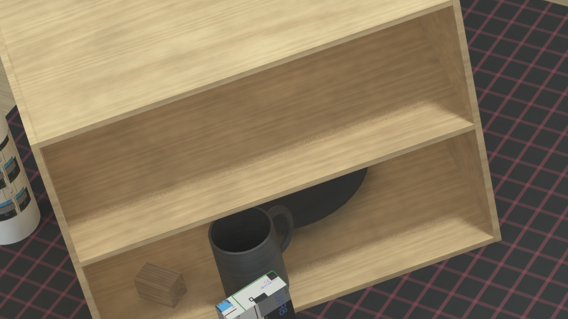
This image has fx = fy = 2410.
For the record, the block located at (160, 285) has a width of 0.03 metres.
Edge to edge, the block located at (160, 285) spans 0.03 metres.
